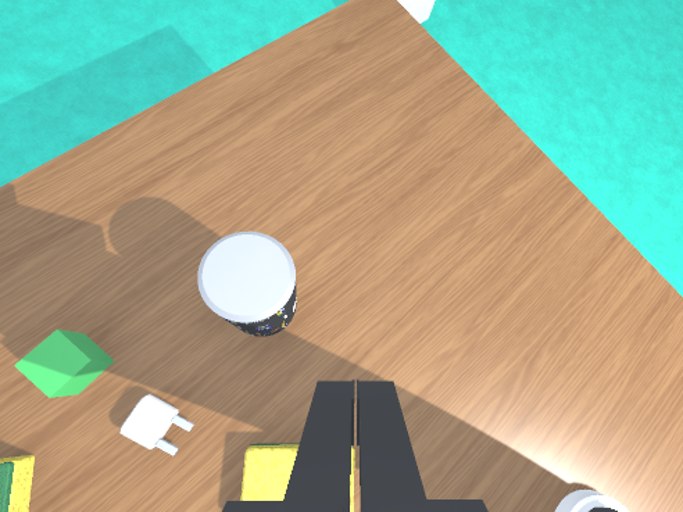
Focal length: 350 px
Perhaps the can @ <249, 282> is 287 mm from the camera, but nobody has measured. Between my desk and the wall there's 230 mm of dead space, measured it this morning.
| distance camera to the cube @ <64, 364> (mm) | 288 |
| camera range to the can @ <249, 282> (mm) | 242 |
